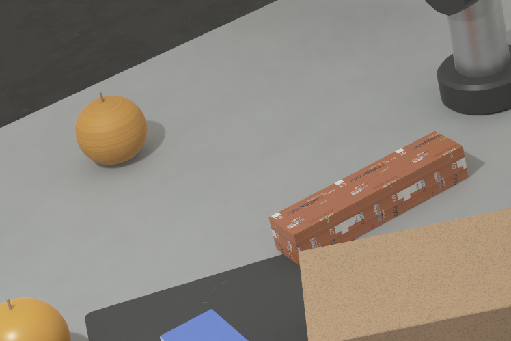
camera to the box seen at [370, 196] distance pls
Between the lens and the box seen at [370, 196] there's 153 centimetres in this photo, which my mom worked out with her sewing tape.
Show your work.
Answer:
Depth = 153.0 cm (from the question)
So the depth is 153.0 cm.
